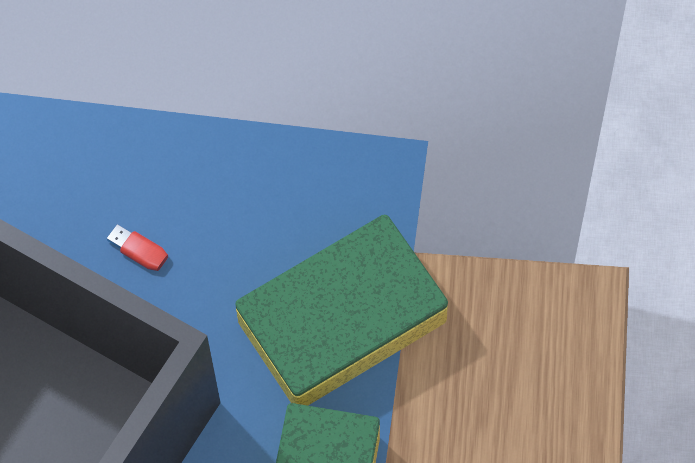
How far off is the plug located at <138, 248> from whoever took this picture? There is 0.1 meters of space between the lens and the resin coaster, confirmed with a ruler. Approximately 1.5 meters
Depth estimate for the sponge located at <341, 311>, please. Approximately 1.4 meters
